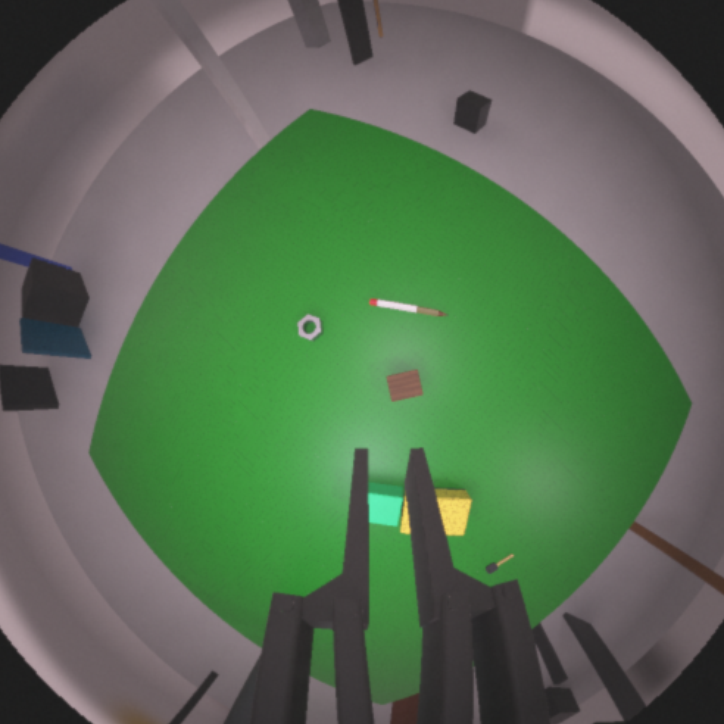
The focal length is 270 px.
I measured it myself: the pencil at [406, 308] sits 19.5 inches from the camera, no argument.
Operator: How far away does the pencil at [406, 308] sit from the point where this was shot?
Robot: It's 19.5 inches, as stated.
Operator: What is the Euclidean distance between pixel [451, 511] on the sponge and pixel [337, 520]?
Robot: 9.1 inches
